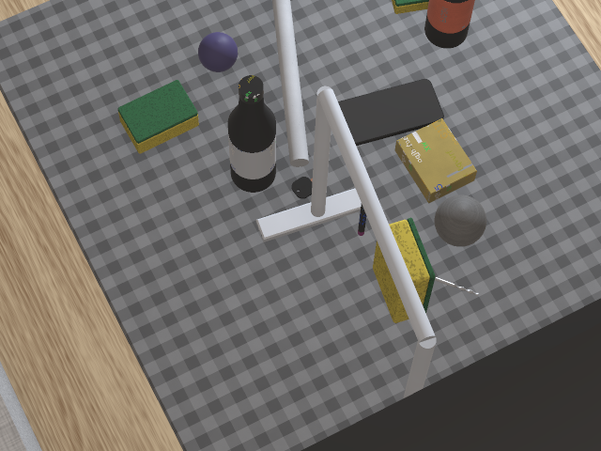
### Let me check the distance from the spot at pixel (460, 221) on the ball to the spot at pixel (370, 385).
It's about 0.24 metres.

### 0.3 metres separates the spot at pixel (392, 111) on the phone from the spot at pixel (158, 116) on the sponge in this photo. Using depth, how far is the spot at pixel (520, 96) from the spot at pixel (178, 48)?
I get 0.45 metres.

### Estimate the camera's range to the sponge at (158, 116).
Depth: 1.93 metres.

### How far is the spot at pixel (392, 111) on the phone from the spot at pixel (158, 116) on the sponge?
I get 0.3 metres.

